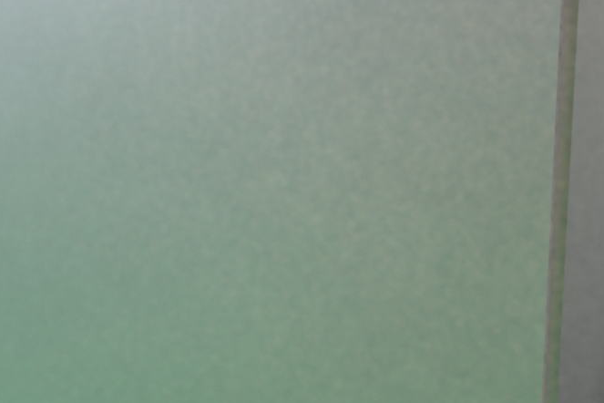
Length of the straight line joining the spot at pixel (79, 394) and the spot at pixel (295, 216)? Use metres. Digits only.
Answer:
0.095
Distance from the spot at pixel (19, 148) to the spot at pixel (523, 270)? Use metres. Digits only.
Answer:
0.141
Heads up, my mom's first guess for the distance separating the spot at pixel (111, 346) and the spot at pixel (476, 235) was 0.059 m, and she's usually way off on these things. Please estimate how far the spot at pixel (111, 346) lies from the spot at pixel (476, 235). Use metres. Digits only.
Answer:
0.115
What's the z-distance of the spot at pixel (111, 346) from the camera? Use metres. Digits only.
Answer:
0.416
